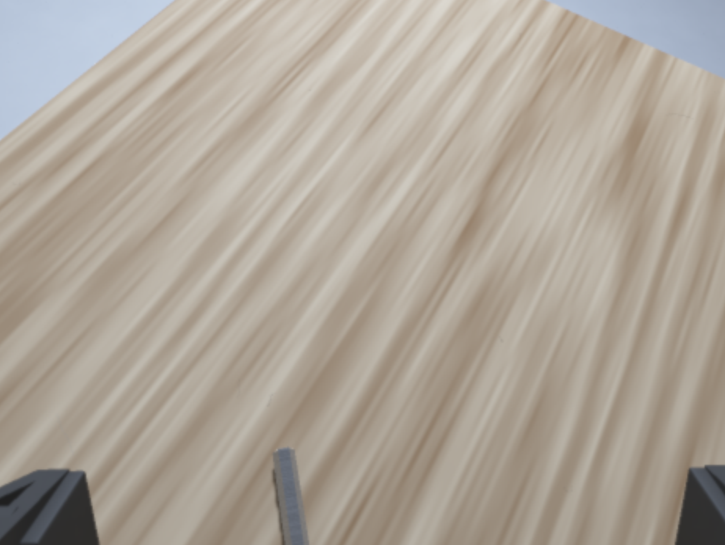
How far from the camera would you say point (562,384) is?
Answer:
Approximately 25.7 centimeters.
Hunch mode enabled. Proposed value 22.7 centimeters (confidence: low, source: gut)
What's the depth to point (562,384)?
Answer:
Approximately 25.7 centimeters.
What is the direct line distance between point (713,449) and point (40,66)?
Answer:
Approximately 127.2 centimeters.
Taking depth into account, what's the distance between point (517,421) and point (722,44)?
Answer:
Approximately 154.4 centimeters.
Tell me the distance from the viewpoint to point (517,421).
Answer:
Approximately 24.7 centimeters.
